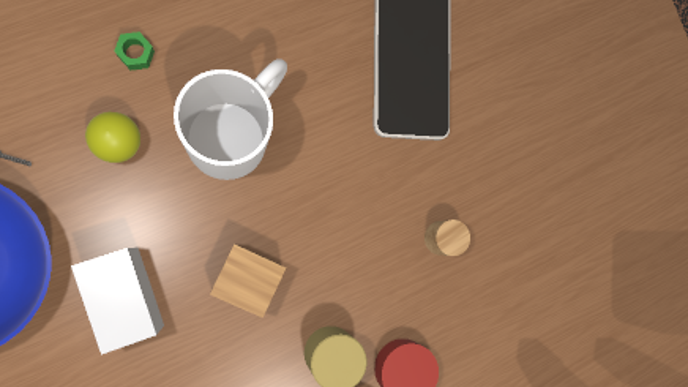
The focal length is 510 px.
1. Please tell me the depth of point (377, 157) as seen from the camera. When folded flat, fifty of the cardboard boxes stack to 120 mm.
about 470 mm
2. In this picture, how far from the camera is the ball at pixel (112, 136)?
about 387 mm
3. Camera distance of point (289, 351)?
about 438 mm
